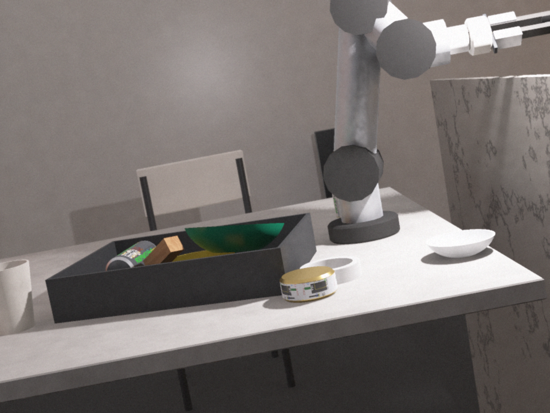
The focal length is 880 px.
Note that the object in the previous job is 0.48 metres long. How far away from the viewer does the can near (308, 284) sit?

about 1.29 metres

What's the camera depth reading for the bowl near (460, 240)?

about 1.47 metres

